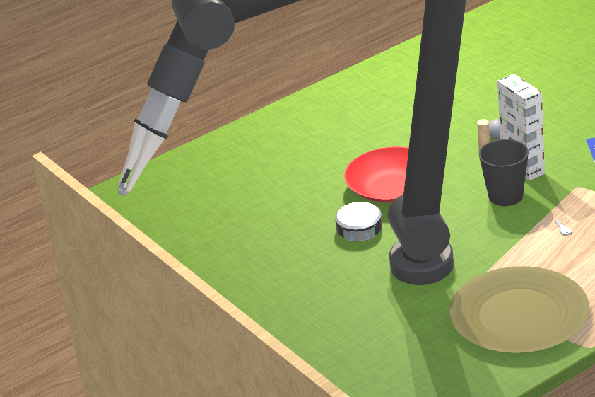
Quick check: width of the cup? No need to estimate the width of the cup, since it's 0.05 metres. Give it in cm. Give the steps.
True size ~ 5.0 cm (your figure)
No estimate is needed, so the answer is 5.0 cm.
